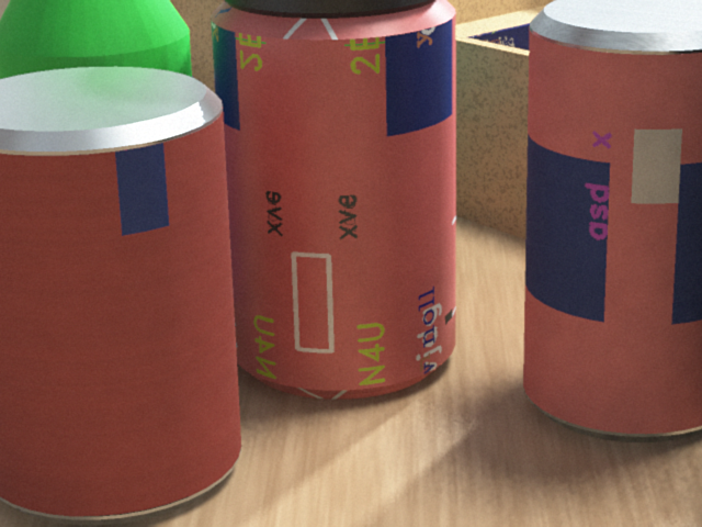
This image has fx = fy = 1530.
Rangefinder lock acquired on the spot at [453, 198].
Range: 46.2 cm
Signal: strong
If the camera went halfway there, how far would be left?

23.1 cm

